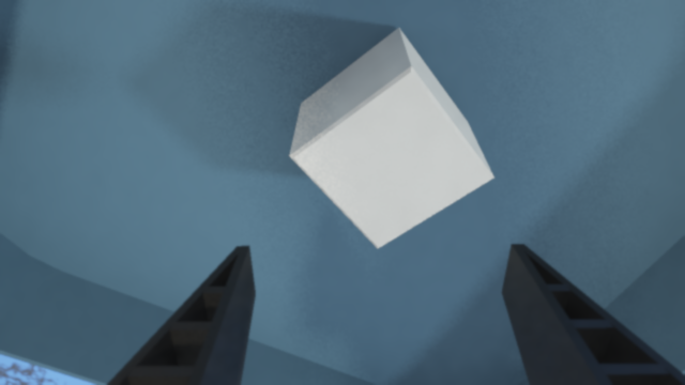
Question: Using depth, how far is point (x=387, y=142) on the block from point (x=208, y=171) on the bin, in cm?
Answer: Approximately 9.7cm

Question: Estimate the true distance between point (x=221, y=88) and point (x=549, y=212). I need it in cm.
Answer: Approximately 15.6cm

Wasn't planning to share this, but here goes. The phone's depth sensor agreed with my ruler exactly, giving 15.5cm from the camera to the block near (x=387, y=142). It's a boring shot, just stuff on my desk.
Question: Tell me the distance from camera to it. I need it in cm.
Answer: 15.5cm

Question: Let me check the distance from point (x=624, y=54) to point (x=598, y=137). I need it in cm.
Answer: Approximately 3.3cm

